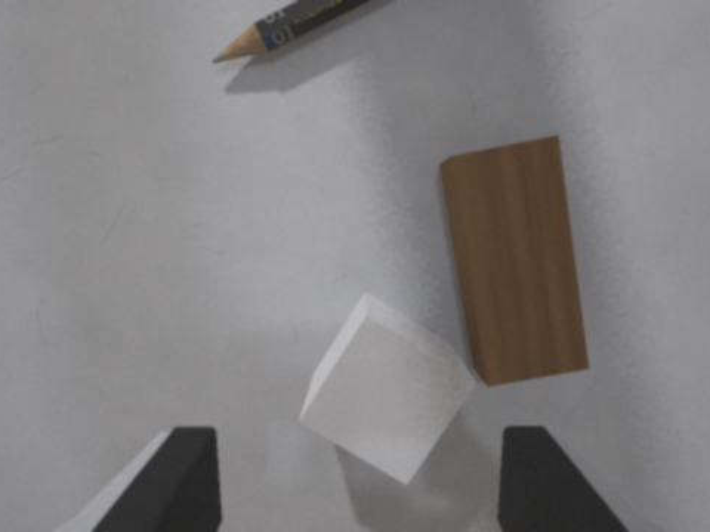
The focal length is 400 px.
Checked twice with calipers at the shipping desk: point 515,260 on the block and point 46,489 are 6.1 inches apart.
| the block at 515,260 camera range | 4 inches |
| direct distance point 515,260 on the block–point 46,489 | 6.1 inches |
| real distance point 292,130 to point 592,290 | 3.8 inches |
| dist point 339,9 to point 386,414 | 3.9 inches |
